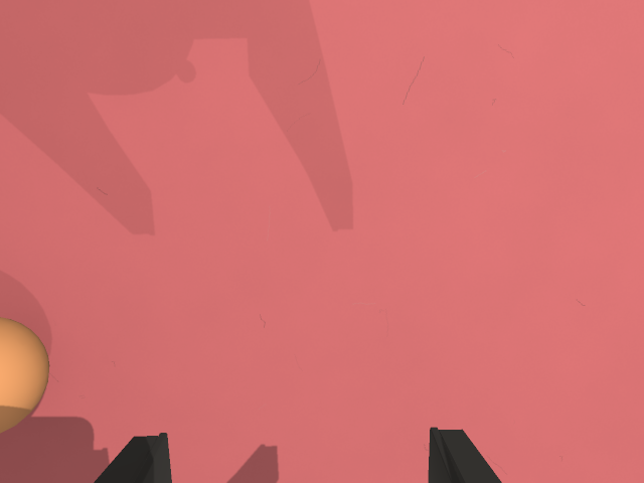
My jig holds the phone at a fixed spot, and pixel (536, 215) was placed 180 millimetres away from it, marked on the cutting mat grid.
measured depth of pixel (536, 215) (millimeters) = 180
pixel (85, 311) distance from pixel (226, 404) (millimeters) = 66
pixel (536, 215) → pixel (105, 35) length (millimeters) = 170
